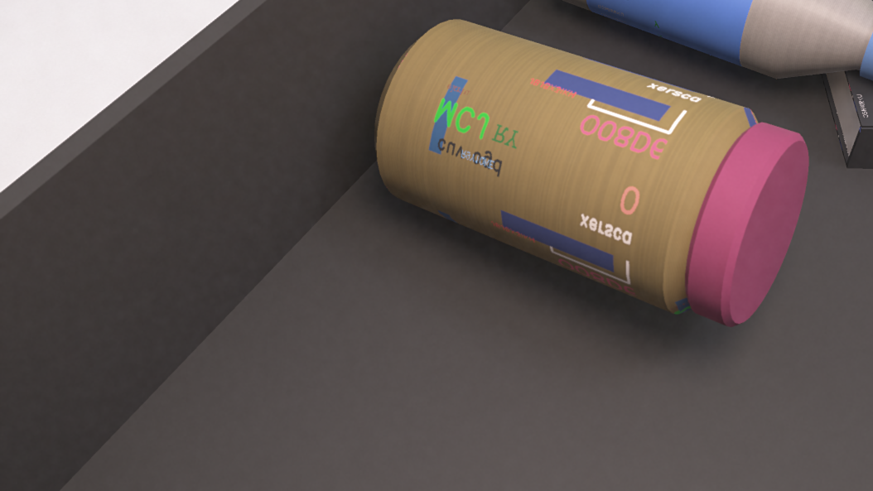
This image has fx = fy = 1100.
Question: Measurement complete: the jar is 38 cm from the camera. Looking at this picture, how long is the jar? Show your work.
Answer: Distance = 38.0 cm (as stated)
Edge pixels: (378, 107), (792, 235)
Apparent span = √((792 − 378)² + (235 − 107)²) = 433 px
Physical span = distance × apparent span ÷ focal length = 38.0 × 433 ÷ 1100 = 15.0 cm
